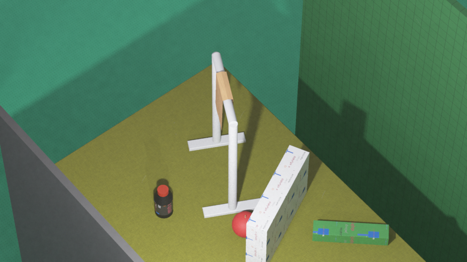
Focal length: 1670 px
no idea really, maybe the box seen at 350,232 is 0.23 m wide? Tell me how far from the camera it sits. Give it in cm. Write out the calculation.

True size ~ 5.5 cm
Edges: (350, 243), (351, 222)
Size in the image = sqrt((351 - 350)**2 + (243 - 222)**2) = 21 px
Distance from the camera = focal length * true size / size in the image = 1670 * 5.5 / 21 = 437.4 cm
